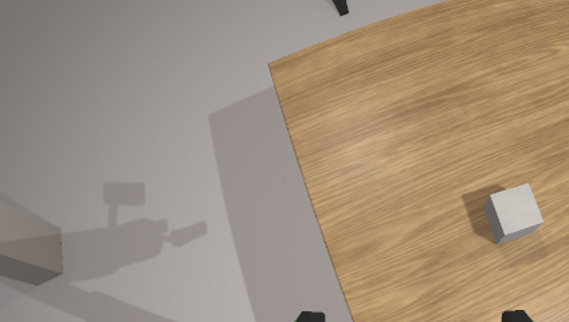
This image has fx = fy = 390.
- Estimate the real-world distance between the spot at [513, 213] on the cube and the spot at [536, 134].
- 12.9 cm.
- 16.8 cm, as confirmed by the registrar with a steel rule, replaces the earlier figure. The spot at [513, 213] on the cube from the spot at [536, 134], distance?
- 16.8 cm.
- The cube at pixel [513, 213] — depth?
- 41.5 cm.
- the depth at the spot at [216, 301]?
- 164.5 cm.
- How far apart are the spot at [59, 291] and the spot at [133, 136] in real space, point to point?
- 102.4 cm.
